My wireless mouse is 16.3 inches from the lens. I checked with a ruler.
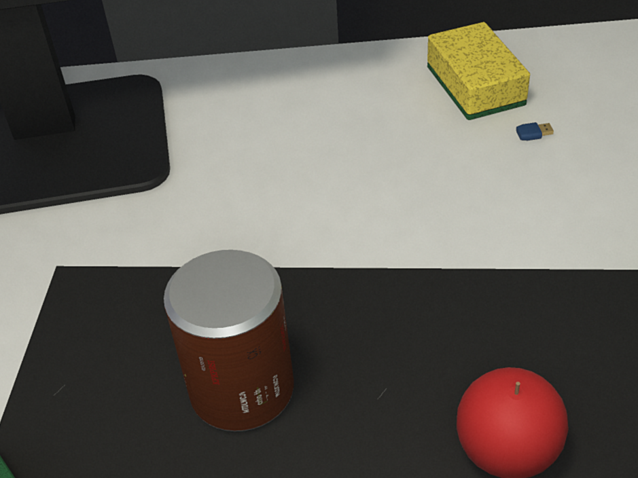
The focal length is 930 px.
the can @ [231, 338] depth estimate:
22.3 inches
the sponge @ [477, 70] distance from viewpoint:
33.8 inches
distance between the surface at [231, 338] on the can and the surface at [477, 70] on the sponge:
16.4 inches
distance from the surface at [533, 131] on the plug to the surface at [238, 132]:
10.8 inches
